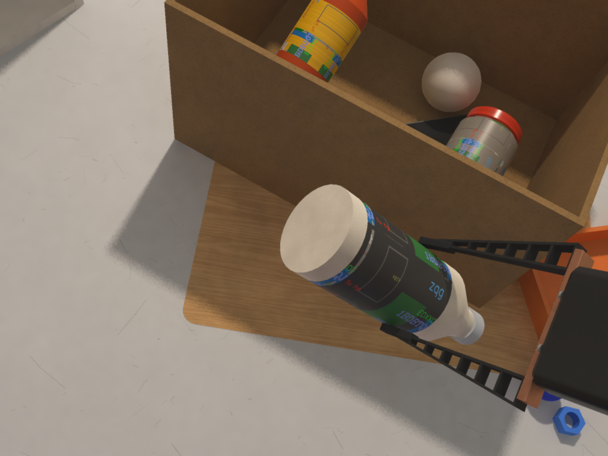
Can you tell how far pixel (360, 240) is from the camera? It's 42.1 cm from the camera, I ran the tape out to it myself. The depth is 42.1 cm.
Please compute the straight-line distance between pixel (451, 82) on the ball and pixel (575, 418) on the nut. Straight line: 40.4 cm.
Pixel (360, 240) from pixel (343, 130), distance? It comes to 19.3 cm.
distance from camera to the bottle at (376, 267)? The depth is 43.4 cm.
